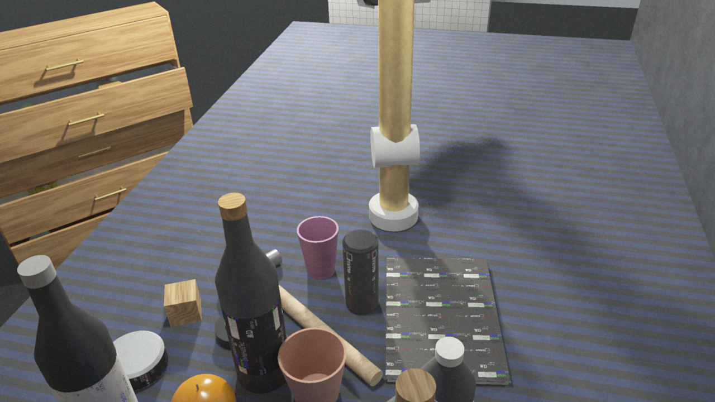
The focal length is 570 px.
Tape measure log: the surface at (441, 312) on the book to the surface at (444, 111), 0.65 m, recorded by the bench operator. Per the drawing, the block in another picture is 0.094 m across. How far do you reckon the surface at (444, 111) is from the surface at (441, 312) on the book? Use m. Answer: 0.65
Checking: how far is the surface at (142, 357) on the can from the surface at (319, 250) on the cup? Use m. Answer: 0.283
